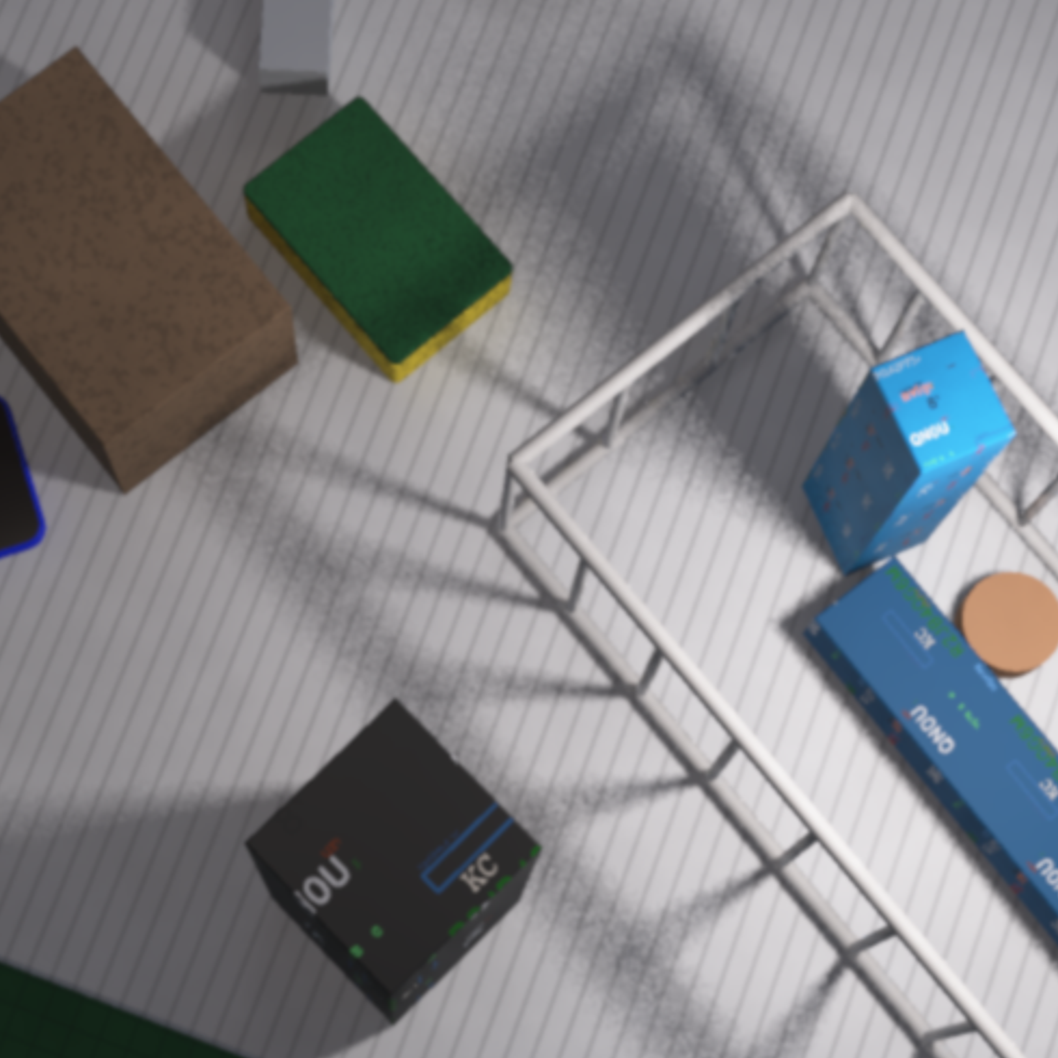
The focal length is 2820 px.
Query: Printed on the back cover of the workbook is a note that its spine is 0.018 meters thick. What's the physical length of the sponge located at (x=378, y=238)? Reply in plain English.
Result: Maybe 0.11 meters.
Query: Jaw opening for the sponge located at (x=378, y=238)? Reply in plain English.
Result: 0.072 meters or so.
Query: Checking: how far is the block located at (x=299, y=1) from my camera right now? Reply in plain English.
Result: About 1.252 meters.
